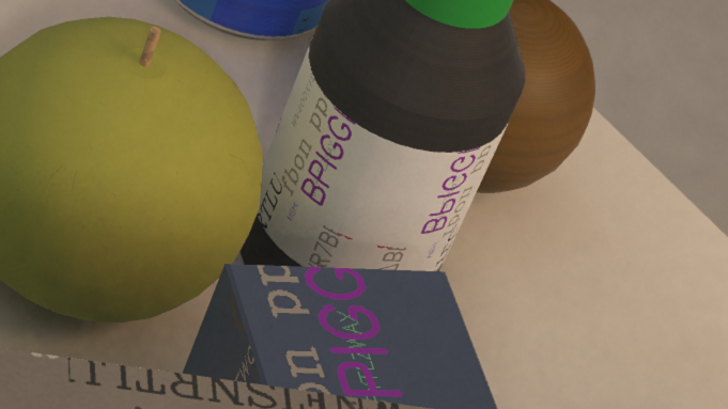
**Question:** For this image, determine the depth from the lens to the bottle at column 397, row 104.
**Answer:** ~25.1 in

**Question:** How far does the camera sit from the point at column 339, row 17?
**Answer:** ~25.5 in

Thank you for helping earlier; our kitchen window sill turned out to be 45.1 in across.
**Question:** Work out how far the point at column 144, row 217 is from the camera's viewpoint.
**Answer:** ~24.2 in

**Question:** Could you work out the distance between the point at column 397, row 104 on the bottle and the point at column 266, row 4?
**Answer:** ~4.7 in

